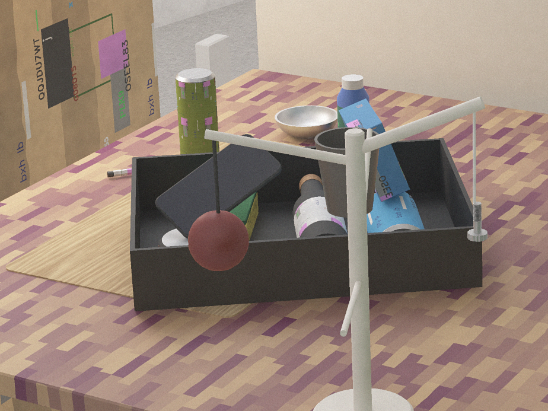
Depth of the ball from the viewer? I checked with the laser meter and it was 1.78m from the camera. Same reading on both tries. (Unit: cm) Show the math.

Depth ≈ 178.0 cm, as given
Answer: 178.0 cm
